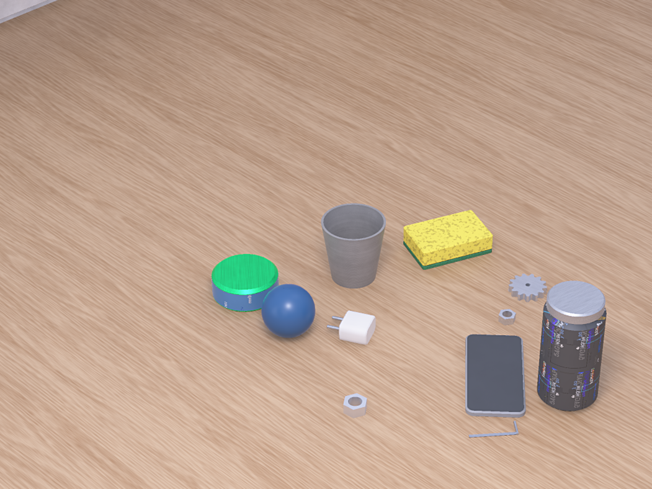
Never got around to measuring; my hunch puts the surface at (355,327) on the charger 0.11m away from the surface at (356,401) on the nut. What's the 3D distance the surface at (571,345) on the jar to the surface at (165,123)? 0.84m
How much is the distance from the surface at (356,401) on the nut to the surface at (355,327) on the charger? 0.12m
